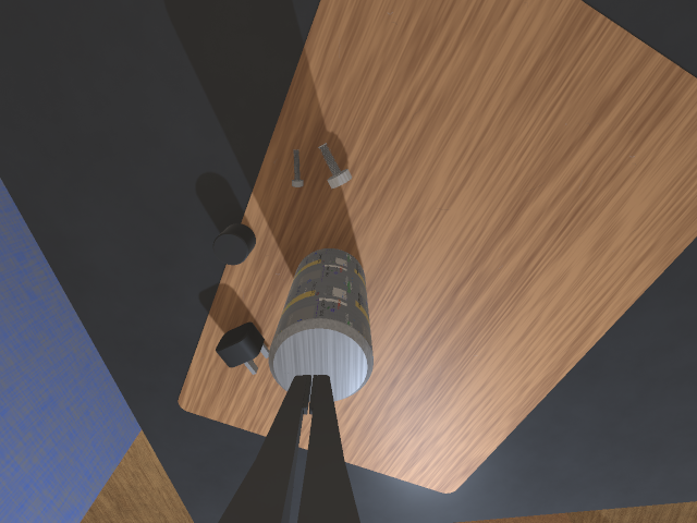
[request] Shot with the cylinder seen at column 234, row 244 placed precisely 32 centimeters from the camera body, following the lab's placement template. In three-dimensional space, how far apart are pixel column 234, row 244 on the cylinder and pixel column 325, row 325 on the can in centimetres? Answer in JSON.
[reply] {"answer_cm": 14.6}
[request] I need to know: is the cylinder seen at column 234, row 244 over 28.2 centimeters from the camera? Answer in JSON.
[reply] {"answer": true}
